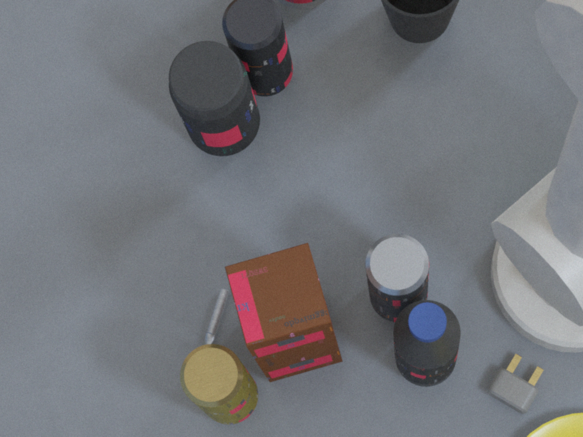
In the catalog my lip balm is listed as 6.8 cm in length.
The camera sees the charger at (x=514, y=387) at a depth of 133 cm.
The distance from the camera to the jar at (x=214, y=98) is 130 cm.
